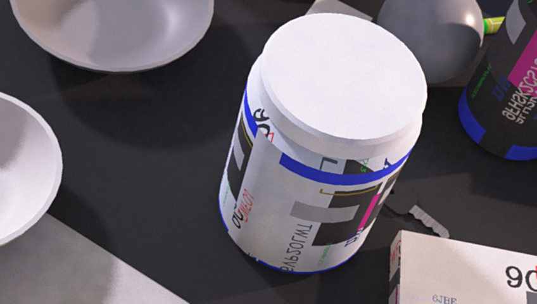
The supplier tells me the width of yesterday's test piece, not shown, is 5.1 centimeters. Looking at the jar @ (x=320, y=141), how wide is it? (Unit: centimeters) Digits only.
8.3

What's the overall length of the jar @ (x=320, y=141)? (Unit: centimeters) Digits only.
14

